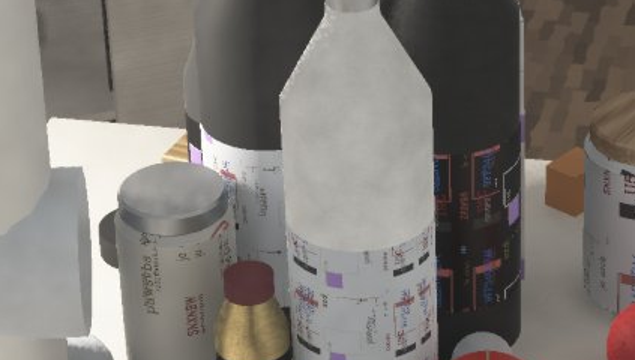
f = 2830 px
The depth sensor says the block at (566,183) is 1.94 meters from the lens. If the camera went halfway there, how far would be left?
It works out to 0.97 meters.
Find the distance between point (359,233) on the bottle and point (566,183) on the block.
It comes to 0.35 meters.
